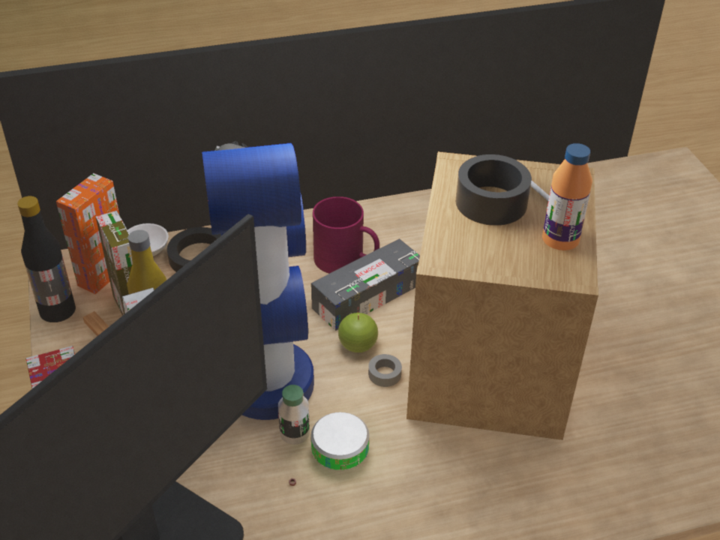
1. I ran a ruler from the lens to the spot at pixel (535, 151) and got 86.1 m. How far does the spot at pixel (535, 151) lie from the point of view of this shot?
About 86.1 in, going by the photo. Is 86.1 m a typo?
